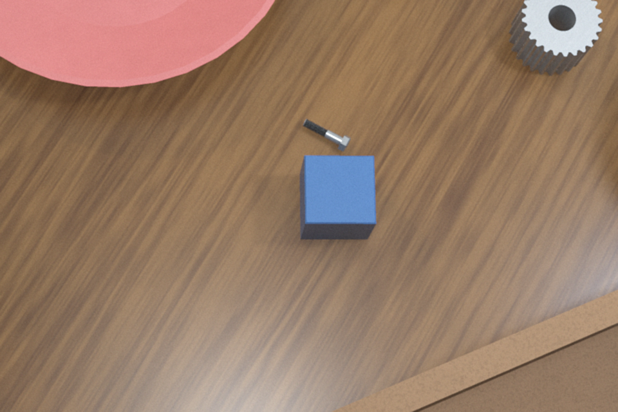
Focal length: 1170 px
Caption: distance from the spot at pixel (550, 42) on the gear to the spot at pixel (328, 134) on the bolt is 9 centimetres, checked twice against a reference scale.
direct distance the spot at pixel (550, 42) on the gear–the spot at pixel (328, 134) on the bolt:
9 centimetres
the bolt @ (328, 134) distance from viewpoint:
44 centimetres
